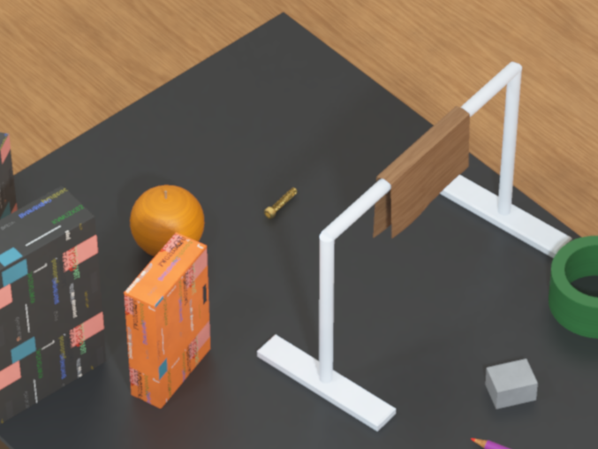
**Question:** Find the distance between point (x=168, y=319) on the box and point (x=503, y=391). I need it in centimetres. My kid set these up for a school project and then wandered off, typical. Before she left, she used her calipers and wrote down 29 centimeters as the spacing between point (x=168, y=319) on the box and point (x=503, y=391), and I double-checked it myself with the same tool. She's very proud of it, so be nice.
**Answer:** The direct distance between point (x=168, y=319) on the box and point (x=503, y=391) works out to 29 centimeters.

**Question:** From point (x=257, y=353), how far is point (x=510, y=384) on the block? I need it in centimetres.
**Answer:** As the crow flies, point (x=510, y=384) on the block to point (x=257, y=353) is 22 centimeters.

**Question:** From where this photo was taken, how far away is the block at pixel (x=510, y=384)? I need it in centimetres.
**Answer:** The distance from the camera to the block at pixel (x=510, y=384) is 239 centimeters.

